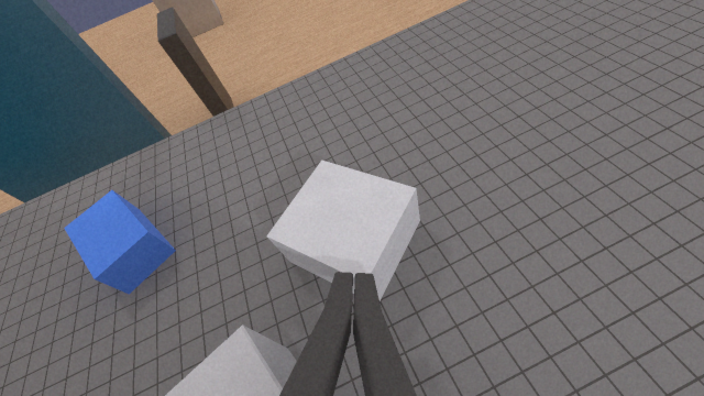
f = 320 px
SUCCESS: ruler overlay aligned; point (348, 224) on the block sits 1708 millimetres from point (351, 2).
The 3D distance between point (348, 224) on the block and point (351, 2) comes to 1708 millimetres.
